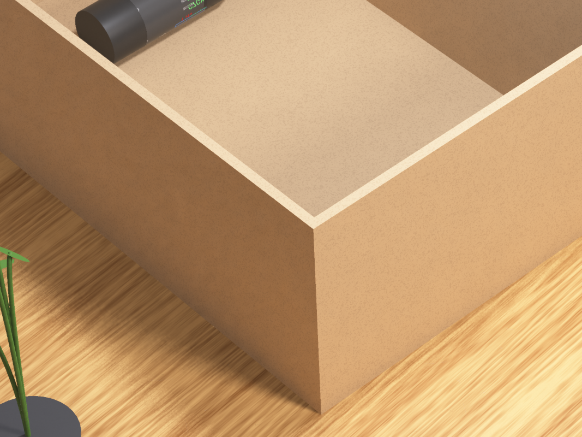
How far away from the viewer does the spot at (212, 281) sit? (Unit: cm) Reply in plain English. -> Seen from the camera, the spot at (212, 281) lies at a depth of 250 cm.
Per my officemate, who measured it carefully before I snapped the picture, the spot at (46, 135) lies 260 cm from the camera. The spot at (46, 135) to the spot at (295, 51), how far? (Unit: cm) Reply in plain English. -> As the crow flies, the spot at (46, 135) to the spot at (295, 51) is 30 cm.
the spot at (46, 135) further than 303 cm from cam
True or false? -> False
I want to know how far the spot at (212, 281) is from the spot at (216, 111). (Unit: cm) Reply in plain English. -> The 3D distance between the spot at (212, 281) and the spot at (216, 111) comes to 28 cm.
